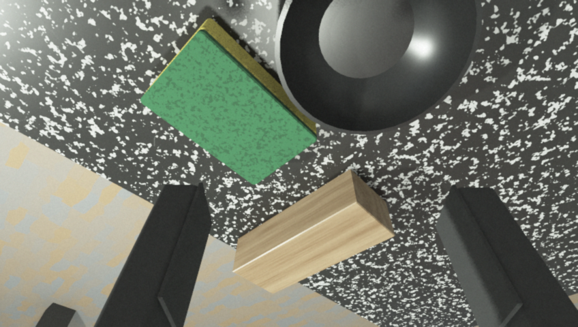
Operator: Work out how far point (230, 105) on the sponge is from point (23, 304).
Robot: roughly 2.593 meters
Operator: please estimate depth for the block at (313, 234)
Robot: roughly 0.295 meters
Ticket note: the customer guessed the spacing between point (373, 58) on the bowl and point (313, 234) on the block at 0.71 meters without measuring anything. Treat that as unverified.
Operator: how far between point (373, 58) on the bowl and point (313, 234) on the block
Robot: roughly 0.157 meters
